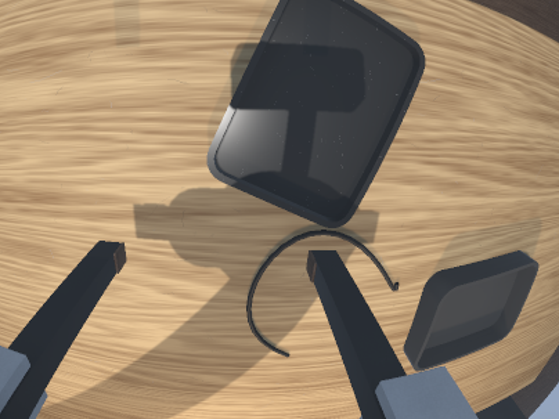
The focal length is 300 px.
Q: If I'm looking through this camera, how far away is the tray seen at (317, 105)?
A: 21 cm.
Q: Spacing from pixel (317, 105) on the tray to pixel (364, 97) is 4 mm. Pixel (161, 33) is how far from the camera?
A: 18 cm.
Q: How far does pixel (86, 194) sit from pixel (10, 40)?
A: 16 cm.
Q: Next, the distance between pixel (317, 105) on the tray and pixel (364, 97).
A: That 4 mm doesn't fit this picture. I'd estimate 4 cm.
